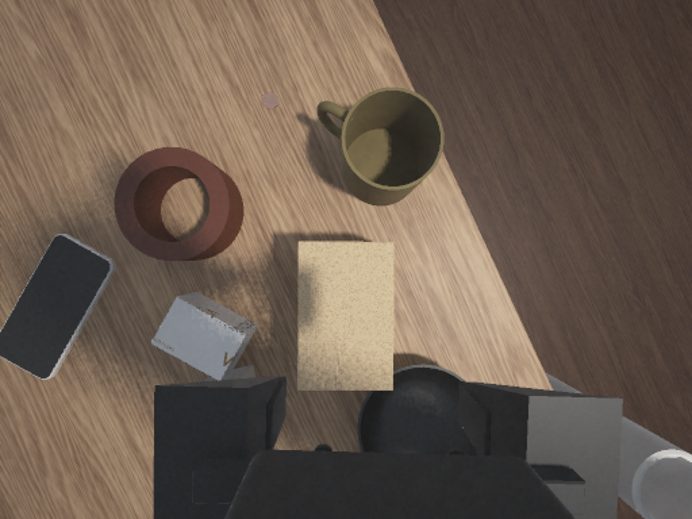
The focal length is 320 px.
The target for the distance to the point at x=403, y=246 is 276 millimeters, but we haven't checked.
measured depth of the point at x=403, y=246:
369 millimeters
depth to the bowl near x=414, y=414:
366 millimeters
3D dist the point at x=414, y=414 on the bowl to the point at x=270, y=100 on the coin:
397 millimeters
